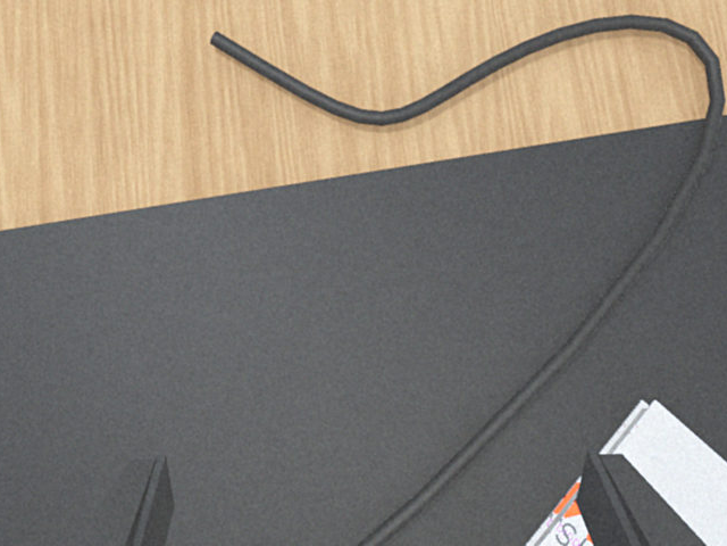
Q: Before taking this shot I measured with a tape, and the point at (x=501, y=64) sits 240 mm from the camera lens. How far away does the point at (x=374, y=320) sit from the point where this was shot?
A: approximately 224 mm
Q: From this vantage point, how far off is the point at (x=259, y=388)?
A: approximately 217 mm
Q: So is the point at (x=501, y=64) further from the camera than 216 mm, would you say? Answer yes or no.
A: yes
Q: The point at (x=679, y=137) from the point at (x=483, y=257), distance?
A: approximately 84 mm
